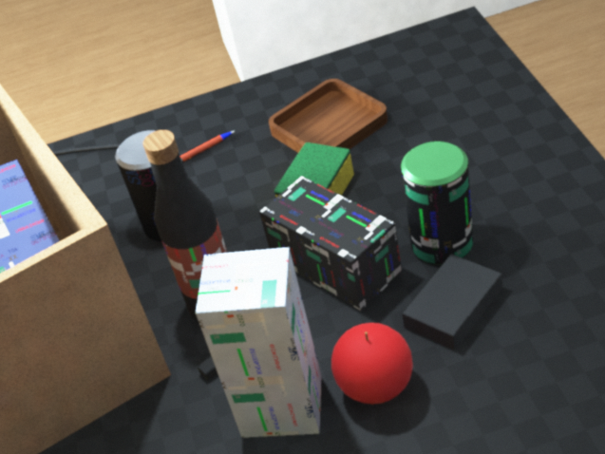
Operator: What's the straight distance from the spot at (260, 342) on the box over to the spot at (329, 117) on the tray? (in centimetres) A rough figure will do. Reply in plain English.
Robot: It's about 50 cm.
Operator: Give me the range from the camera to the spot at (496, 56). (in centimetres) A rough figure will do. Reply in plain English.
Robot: Looks like 131 cm.
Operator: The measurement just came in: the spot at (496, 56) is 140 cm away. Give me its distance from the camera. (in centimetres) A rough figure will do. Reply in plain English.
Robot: The answer is 140 cm.
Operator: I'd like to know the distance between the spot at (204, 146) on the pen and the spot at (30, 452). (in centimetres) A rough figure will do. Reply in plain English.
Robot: I get 50 cm.
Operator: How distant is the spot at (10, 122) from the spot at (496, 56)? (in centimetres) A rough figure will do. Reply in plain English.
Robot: I get 67 cm.
